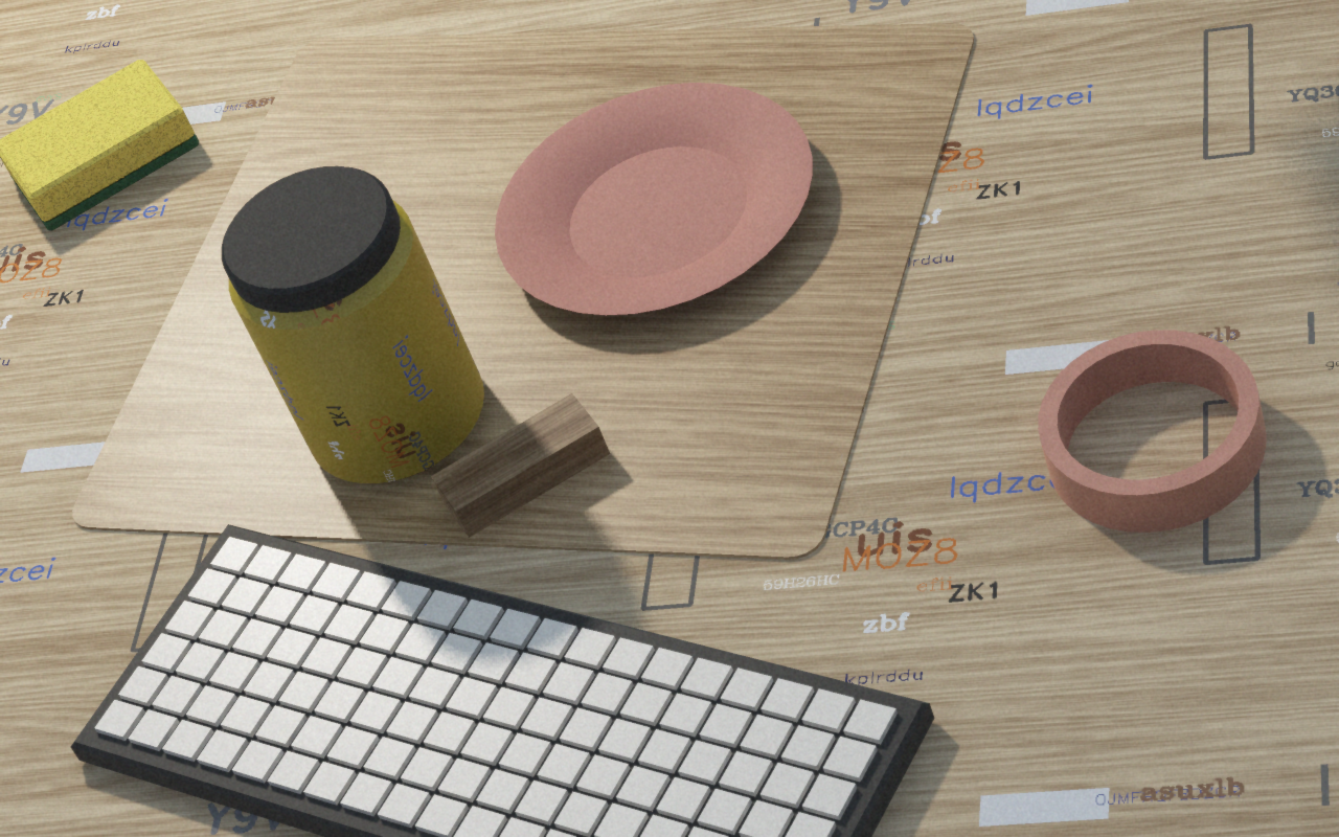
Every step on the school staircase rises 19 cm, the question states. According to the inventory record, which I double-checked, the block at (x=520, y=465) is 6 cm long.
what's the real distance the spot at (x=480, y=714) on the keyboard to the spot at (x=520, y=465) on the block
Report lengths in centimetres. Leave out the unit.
11
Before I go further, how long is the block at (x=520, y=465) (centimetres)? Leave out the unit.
6
